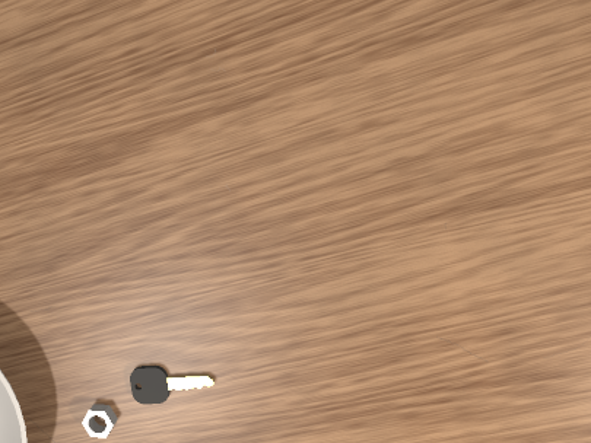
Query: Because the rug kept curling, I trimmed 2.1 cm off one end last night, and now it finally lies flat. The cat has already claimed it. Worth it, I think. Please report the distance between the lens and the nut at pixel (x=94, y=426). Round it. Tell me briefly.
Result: I'd estimate 36 cm.
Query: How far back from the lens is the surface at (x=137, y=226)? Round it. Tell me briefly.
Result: Estimated at 34 cm.
